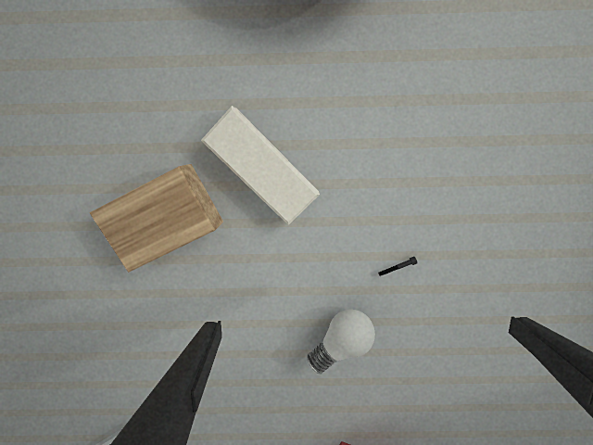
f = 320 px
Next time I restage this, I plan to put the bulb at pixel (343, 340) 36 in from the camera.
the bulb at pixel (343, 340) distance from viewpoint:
7 in
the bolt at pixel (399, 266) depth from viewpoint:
7.4 in
